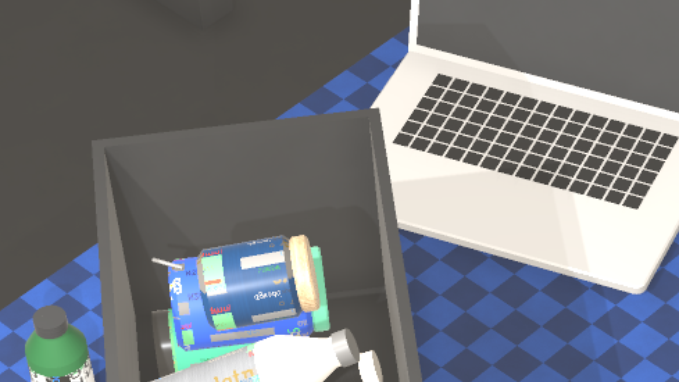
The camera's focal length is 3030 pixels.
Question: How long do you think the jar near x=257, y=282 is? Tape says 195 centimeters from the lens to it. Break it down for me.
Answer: Distance from the camera = 195.0 cm (as stated)
Edge pixels: (200, 292), (315, 271)
Span in pixels = √((315 − 200)² + (292 − 271)²) = 117 px
Real span = distance from the camera × span in pixels / focal length = 195.0 × 117 / 3030 = 7.5 cm
